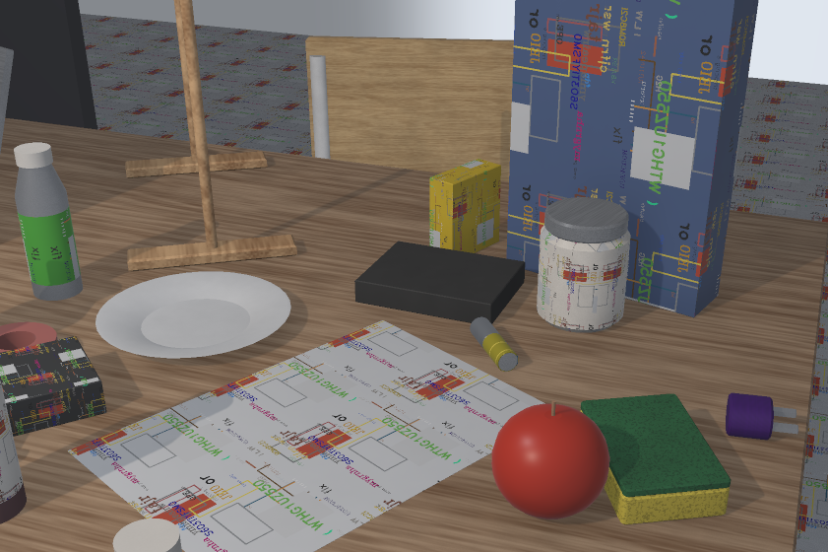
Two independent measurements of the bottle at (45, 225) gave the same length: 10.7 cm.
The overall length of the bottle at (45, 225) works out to 10.7 cm.
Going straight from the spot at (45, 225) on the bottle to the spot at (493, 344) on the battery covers 31 cm.
